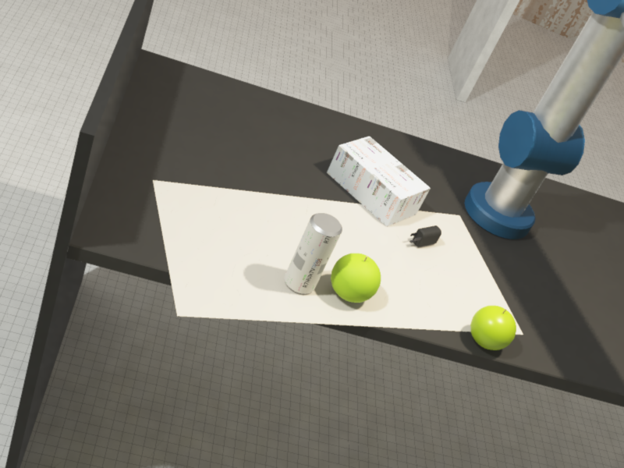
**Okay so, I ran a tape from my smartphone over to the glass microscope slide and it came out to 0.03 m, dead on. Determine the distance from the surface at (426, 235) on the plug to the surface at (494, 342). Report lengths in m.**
0.26

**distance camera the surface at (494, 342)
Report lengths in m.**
1.44

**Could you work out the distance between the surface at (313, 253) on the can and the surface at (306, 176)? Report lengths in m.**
0.34

